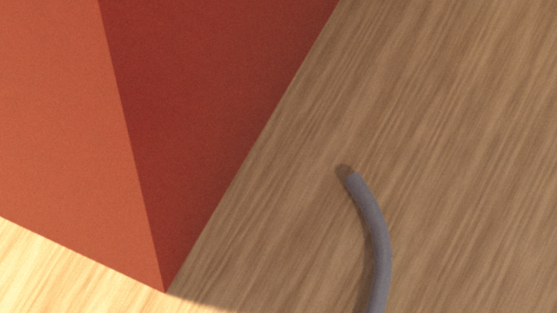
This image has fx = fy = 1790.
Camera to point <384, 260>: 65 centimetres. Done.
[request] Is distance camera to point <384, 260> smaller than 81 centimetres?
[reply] Yes.
